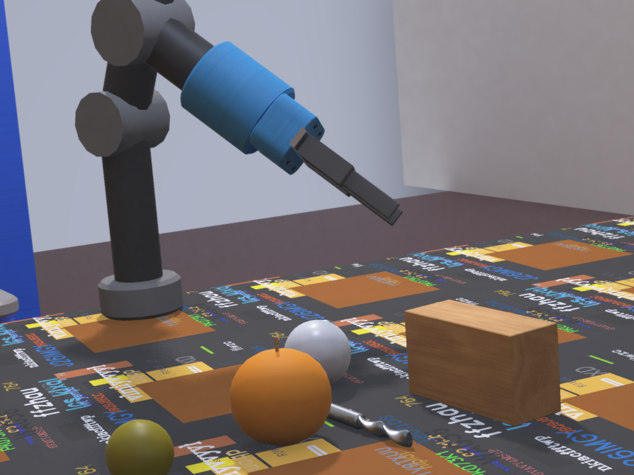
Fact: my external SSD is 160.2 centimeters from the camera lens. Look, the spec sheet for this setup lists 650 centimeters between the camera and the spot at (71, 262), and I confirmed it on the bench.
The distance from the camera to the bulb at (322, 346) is 122.2 centimeters.
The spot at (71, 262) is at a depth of 650 centimeters.
